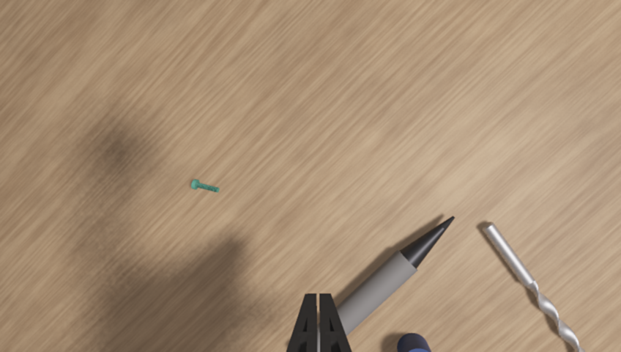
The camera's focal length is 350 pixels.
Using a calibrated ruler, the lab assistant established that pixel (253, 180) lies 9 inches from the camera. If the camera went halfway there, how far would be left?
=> 4.5 inches
